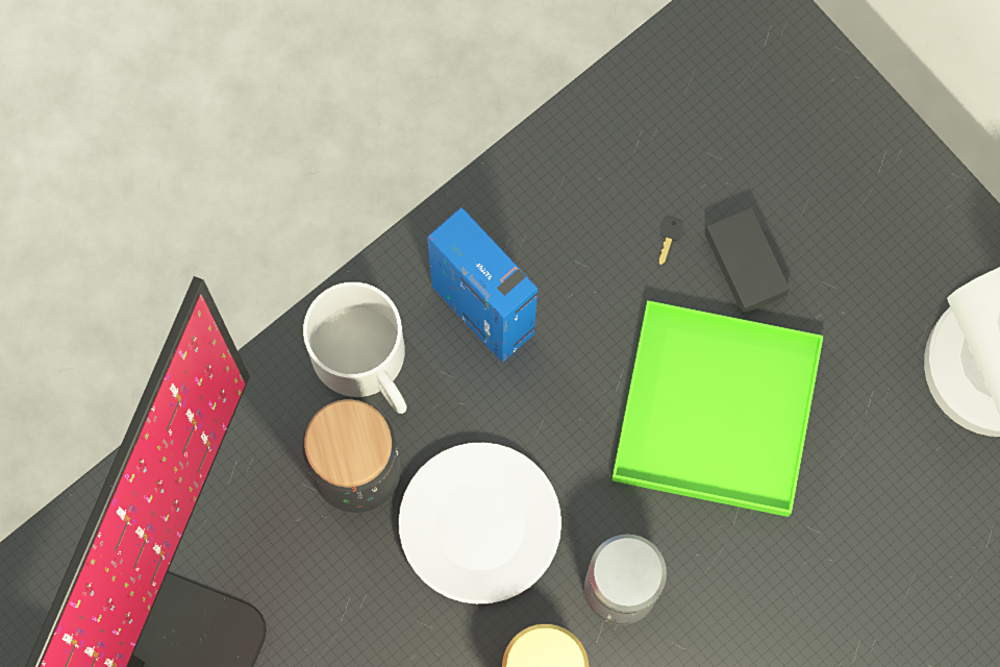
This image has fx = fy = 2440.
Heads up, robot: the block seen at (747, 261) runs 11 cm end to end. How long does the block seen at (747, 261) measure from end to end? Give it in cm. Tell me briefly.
It's 11 cm long.
